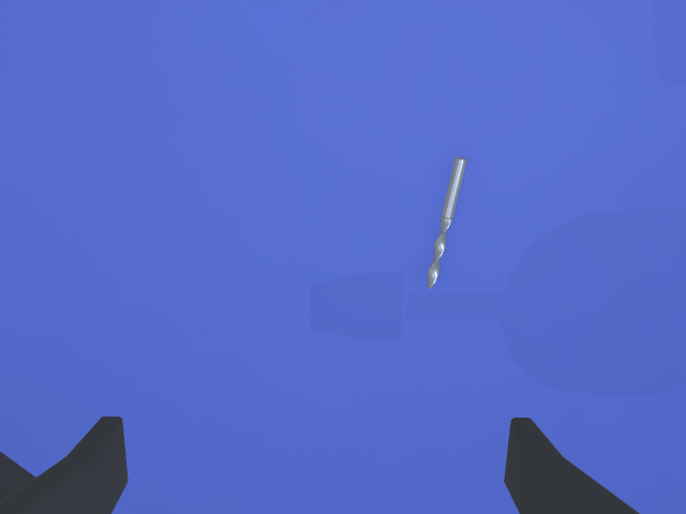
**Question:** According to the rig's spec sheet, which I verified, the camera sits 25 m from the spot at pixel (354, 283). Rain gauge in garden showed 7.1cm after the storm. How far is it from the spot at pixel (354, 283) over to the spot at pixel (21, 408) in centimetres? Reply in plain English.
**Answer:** Estimated: 15.7cm.

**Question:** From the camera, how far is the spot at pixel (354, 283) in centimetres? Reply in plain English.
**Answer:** It looks closer to 25cm, so I'd double-check that 25 m.

